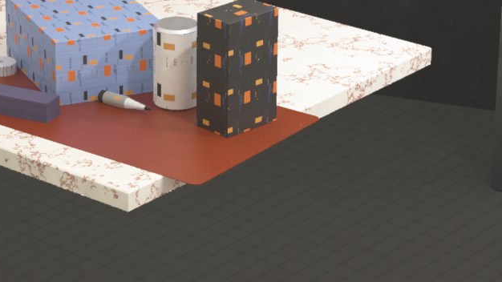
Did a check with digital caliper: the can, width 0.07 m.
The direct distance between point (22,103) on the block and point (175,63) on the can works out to 0.26 m.
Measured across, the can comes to 0.07 m.
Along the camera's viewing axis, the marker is 3.42 m out.
